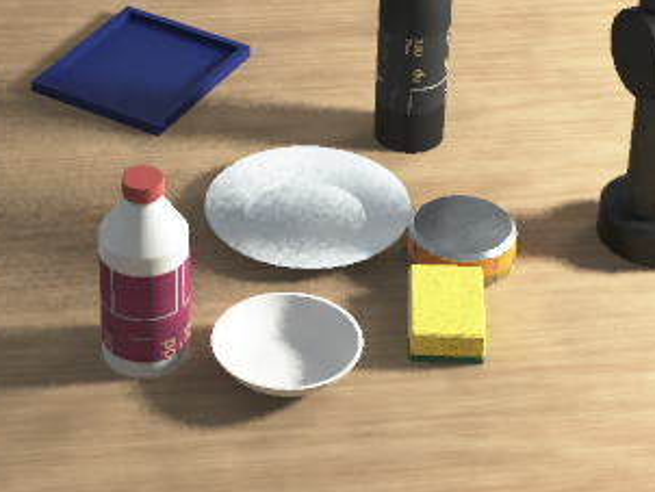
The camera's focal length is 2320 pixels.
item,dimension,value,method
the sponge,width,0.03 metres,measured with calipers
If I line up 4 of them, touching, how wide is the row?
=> Going by the figure you gave, it's 0.12 metres.
